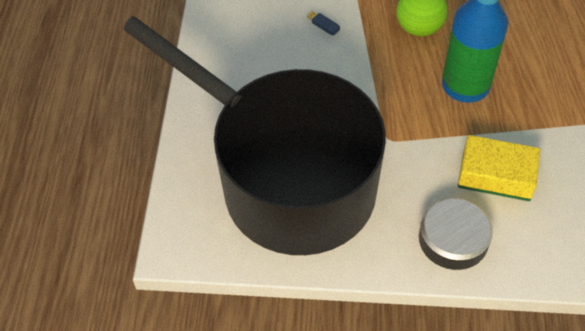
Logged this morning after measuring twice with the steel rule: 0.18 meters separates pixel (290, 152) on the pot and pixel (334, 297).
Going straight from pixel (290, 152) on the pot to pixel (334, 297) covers 0.18 meters.
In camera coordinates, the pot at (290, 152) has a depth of 0.98 meters.
